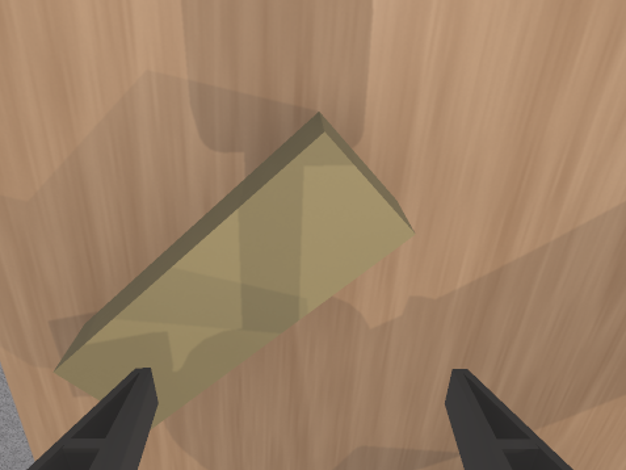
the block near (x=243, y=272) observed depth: 4.4 inches
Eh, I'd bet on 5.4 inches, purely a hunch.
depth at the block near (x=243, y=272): 4.4 inches
